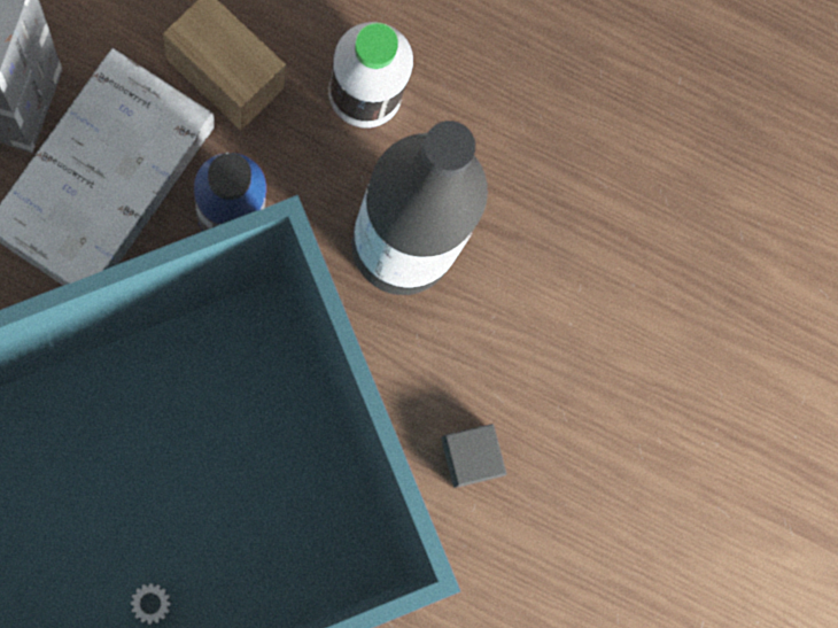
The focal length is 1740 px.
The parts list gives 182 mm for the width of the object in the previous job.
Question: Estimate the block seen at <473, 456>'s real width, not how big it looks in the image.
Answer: 39 mm.

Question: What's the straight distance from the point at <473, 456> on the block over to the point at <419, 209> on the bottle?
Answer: 245 mm.

